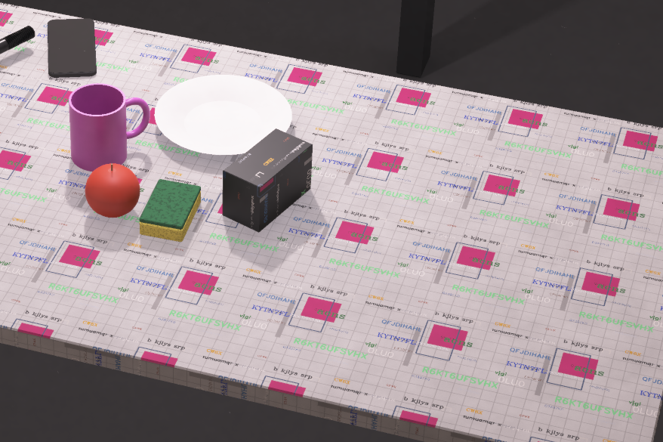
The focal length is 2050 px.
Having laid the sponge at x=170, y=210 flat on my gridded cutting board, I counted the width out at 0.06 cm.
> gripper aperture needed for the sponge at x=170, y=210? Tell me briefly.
I think there's been a mix-up: it looks like 0.06 meters, not 0.06 cm.
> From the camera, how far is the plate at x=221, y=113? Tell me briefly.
I'd estimate 2.87 meters.
